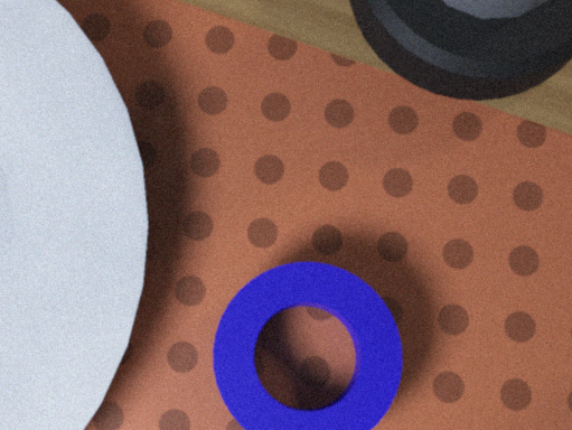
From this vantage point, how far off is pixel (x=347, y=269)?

The distance between the lens and pixel (x=347, y=269) is 34.5 centimeters.

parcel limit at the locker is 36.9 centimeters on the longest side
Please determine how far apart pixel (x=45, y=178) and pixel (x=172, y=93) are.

The straight-line distance between pixel (x=45, y=178) and pixel (x=172, y=93) is 5 centimeters.

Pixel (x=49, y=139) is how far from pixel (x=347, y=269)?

The segment joining pixel (x=347, y=269) and pixel (x=49, y=139) has a length of 10.3 centimeters.

